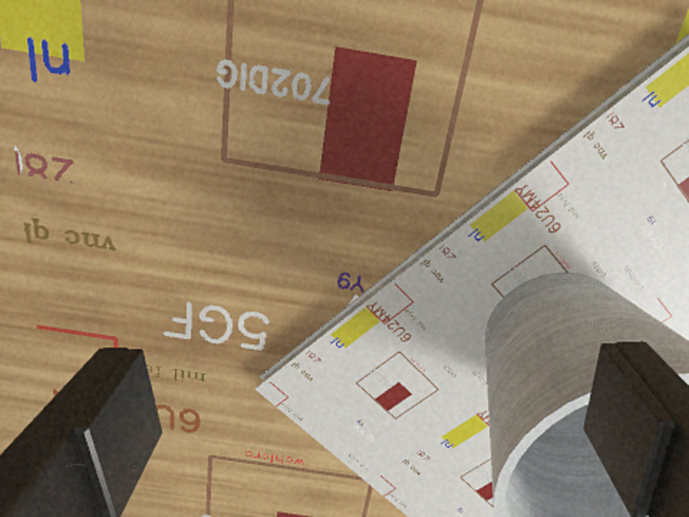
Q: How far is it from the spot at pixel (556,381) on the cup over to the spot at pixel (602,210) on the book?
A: Around 8.6 cm.
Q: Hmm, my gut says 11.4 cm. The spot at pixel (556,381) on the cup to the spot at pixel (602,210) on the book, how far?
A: Around 8.6 cm.
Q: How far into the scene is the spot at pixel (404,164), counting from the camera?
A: Around 20.1 cm.
